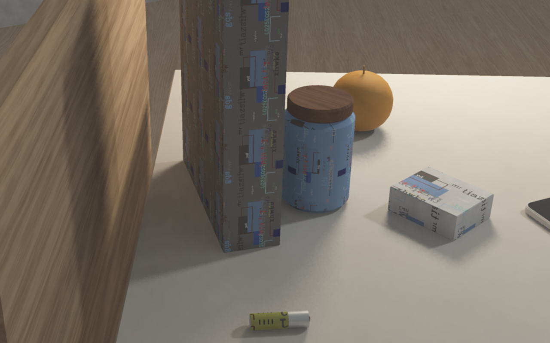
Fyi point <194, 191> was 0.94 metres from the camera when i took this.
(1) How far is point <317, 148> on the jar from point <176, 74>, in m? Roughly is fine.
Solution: 0.43 metres.
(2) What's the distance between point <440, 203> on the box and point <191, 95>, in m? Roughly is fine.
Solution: 0.28 metres.
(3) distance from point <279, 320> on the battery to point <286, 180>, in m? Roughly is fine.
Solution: 0.21 metres.
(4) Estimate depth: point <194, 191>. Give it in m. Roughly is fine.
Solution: 0.94 metres.
